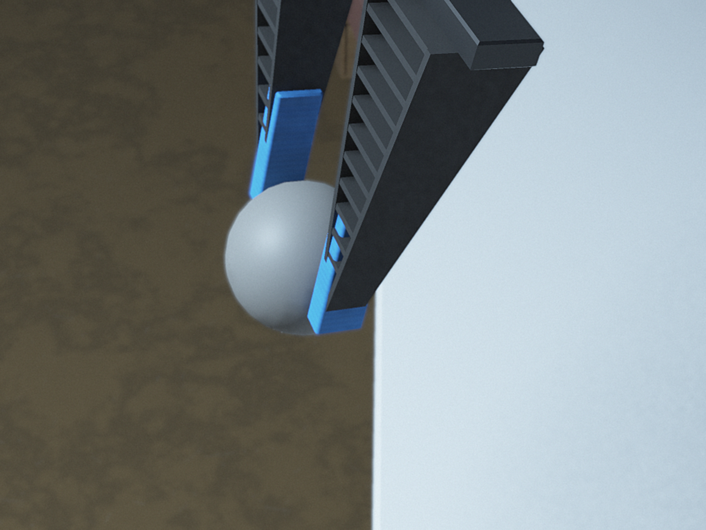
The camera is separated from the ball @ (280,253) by 30.6 cm.
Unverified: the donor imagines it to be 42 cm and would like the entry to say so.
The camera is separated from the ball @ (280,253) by 30.6 cm.
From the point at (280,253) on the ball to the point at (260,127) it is 4 cm.
